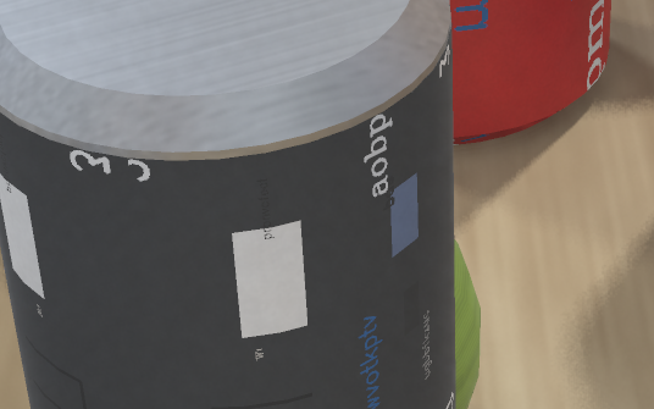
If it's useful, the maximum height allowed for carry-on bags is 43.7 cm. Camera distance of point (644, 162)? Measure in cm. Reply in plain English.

41.7 cm.

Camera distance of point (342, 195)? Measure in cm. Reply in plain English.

I'd say 20.1 cm.

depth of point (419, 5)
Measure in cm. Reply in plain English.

The depth is 20.9 cm.

